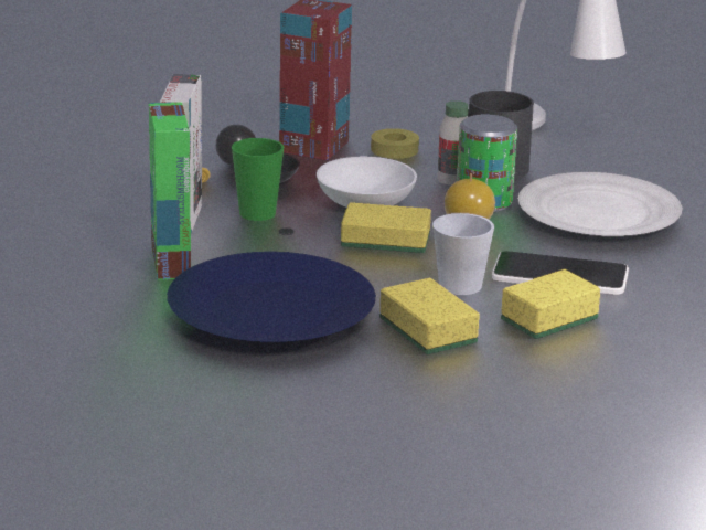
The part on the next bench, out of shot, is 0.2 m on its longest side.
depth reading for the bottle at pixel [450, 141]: 2.58 m
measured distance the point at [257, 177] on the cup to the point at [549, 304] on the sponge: 0.45 m
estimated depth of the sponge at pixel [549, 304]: 2.19 m
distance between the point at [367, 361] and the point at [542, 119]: 0.78 m
